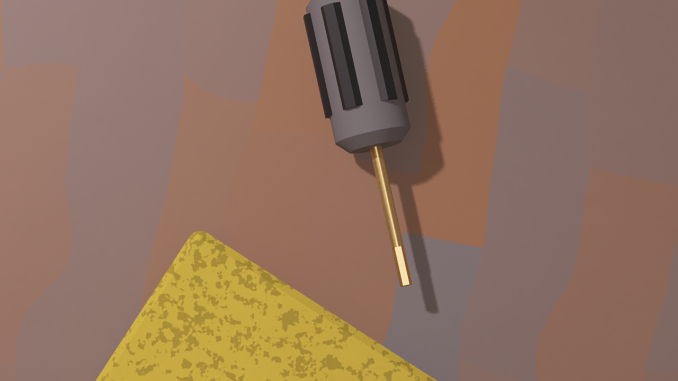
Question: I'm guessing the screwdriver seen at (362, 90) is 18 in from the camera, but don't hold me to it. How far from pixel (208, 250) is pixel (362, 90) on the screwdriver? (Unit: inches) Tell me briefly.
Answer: About 2.2 in, straight-line.

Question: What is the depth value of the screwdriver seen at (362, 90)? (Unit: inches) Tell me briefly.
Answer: 20.3 in or so.

